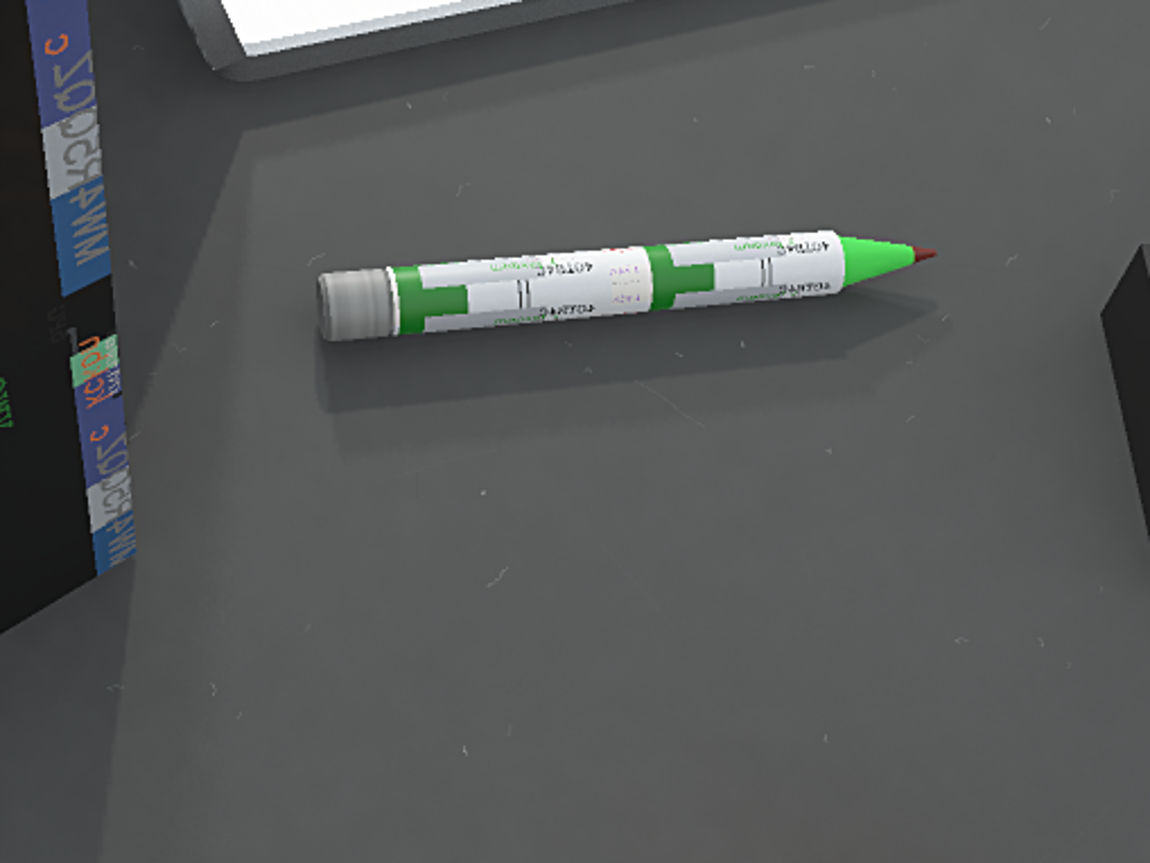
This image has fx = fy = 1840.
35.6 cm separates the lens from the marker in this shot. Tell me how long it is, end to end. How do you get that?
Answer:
Depth = 35.6 cm (given)
Endpoints: (319, 308), (934, 256)
Size in the image = sqrt((934 - 319)^2 + (308 - 256)^2) = 617 px
Actual size = depth * size in the image / focal length = 35.6 * 617 / 1840 = 11.9 cm
